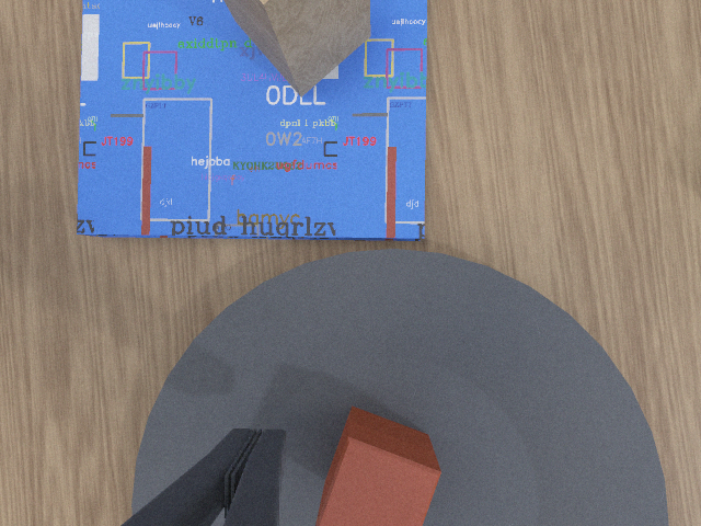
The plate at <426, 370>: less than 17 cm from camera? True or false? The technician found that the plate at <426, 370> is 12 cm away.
True
